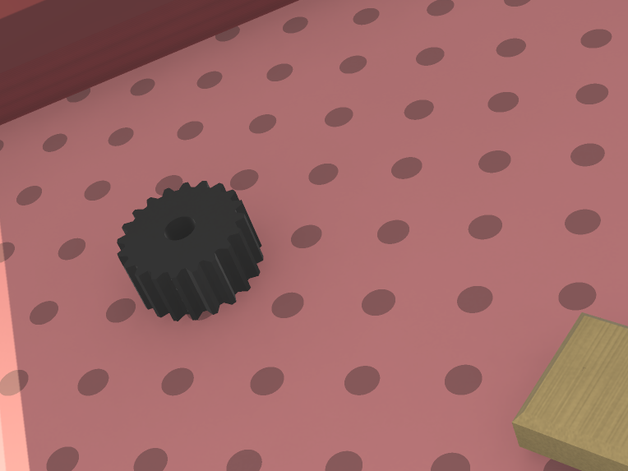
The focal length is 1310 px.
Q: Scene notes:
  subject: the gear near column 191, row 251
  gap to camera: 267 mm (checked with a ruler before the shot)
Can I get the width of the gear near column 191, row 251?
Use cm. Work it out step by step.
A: Distance from the camera ≈ 26.7 cm (given)
Edge pixels: (132, 283), (249, 219)
Apparent size = sqrt((249 - 132)^2 + (283 - 219)^2) = 133 px
Physical size = distance from the camera * apparent size / focal length = 26.7 * 133 / 1310 = 2.7 cm
